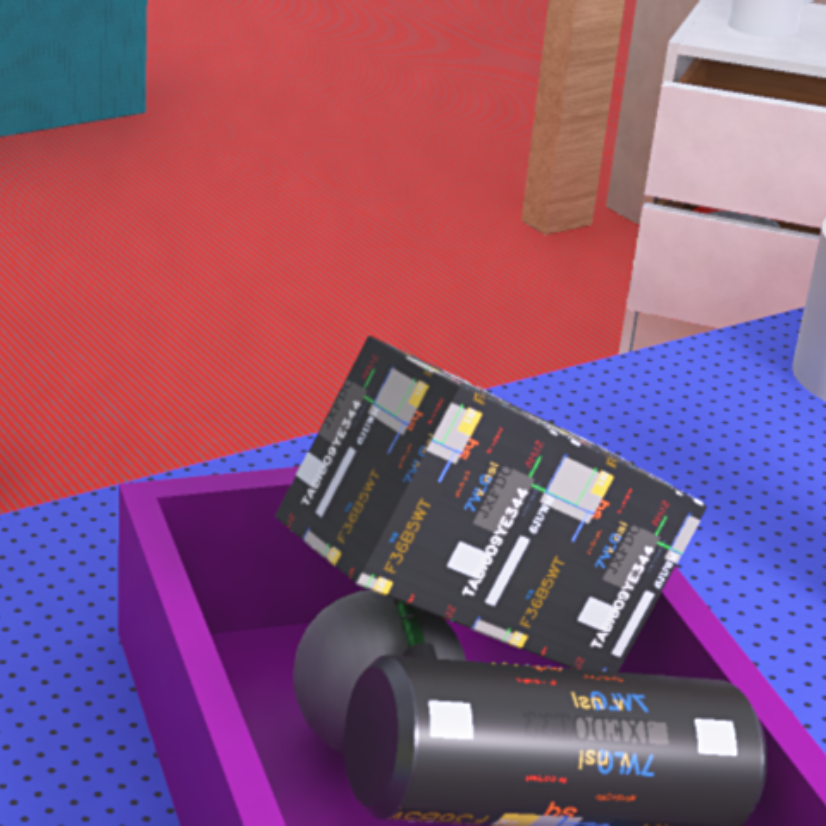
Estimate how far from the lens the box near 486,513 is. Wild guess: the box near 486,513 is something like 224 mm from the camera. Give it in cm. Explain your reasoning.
Real size ≈ 7.6 cm
Endpoints: (441, 614), (536, 417)
Size in pixels = √((536 − 441)² + (614 − 417)²) = 219 px
Focal length ≈ 1850 px
Distance from the camera = focal length × real size ÷ size in pixels = 1850 × 7.6 ÷ 219 = 64.2 cm
